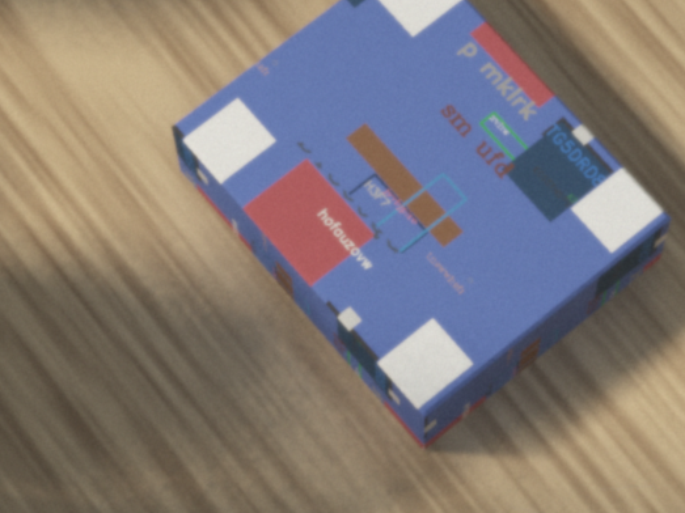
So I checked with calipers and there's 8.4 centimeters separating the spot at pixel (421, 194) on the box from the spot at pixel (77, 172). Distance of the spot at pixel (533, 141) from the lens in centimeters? The depth is 56.3 cm.
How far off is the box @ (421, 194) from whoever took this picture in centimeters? Depth: 55.9 cm.
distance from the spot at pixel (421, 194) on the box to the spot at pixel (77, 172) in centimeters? 8.4 cm, as you mentioned.
